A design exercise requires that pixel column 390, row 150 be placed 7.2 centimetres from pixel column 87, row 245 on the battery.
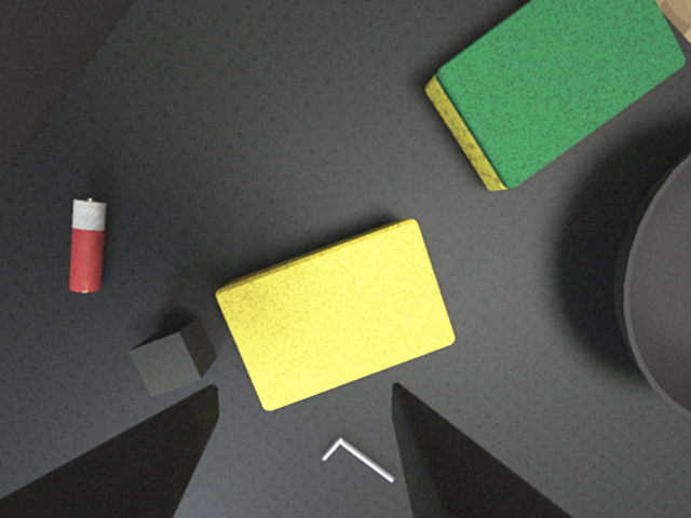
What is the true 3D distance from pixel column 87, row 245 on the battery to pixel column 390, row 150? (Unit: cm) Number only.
17.5

